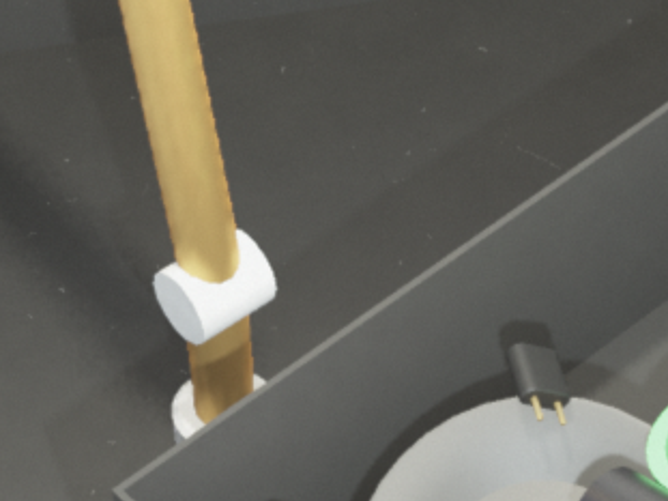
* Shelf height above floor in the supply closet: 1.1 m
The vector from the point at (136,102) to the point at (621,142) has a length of 0.49 m.
